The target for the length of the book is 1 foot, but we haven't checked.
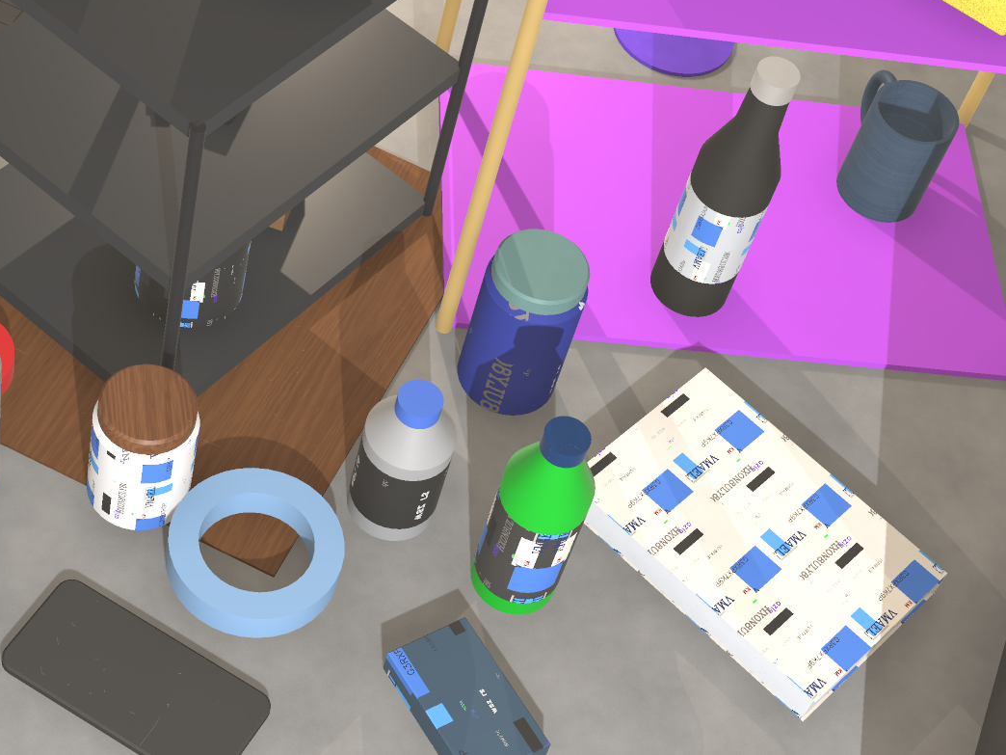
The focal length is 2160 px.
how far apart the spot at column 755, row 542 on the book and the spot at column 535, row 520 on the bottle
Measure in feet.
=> about 0.7 feet
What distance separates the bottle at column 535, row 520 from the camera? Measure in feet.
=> about 4.4 feet
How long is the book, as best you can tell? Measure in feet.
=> about 0.7 feet
